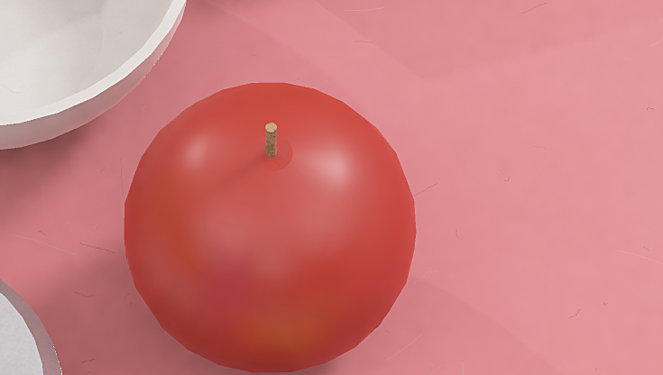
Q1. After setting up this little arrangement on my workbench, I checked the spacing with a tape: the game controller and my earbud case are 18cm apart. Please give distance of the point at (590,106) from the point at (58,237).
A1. Straight line: 14.3cm.

